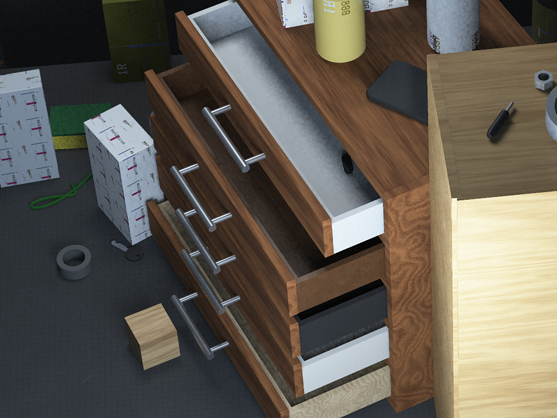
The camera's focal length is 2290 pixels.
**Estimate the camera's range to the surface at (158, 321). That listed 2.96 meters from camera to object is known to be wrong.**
3.08 meters

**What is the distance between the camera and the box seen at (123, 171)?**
3.13 meters

